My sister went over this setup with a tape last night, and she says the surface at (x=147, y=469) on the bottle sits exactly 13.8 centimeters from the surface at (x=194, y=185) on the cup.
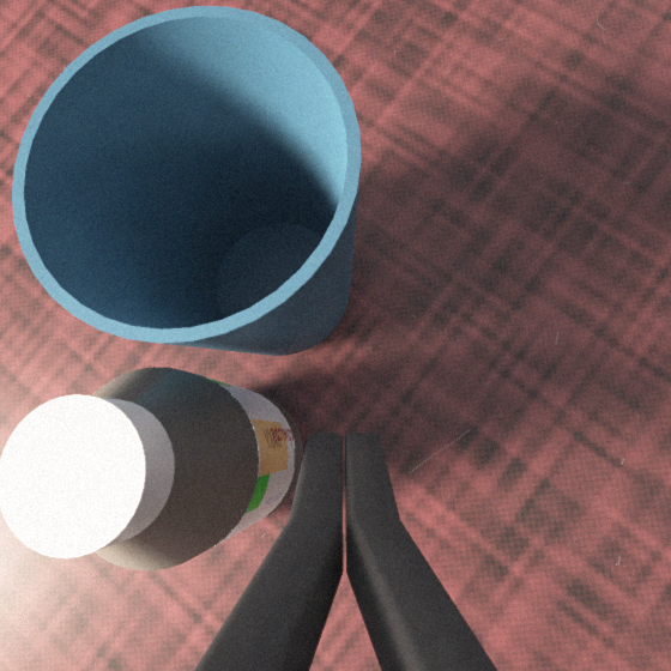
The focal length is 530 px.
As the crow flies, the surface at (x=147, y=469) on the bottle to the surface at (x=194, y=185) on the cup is 13.8 centimeters.
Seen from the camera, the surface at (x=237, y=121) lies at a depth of 19.9 centimeters.
